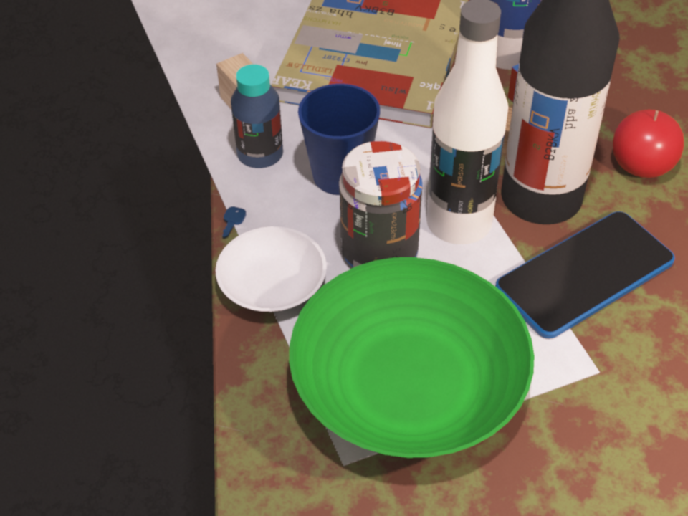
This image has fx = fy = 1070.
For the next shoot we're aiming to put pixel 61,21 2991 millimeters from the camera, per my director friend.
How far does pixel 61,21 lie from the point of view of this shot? 2340 millimeters
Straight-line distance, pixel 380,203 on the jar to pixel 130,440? 924 millimeters
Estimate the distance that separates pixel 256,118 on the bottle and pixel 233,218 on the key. 94 millimeters
